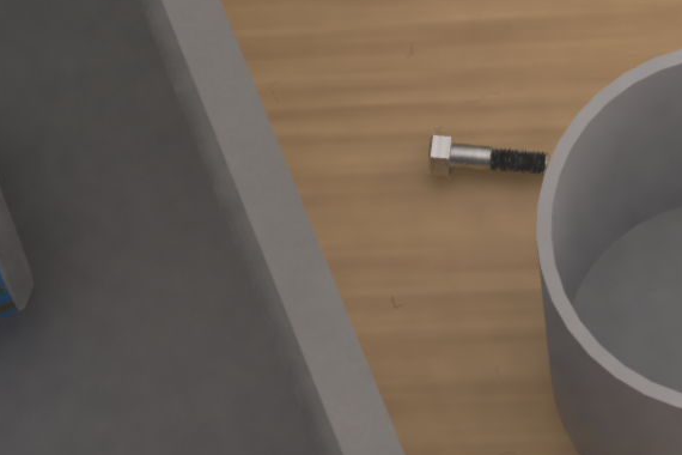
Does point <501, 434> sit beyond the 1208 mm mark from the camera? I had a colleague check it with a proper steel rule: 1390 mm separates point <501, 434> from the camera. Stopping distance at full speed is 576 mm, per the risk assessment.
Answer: Yes.
